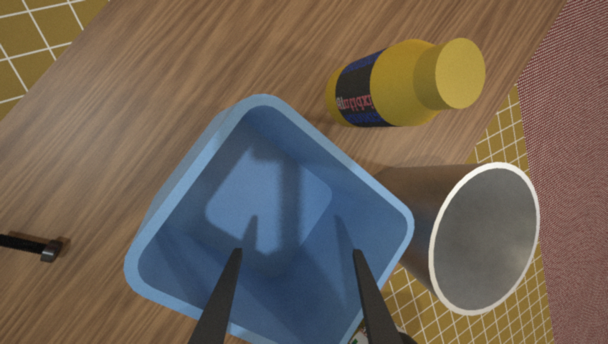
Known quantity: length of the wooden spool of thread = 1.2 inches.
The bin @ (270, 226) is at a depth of 8 inches.
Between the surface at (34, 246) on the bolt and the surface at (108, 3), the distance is 5 inches.
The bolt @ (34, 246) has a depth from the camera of 6 inches.
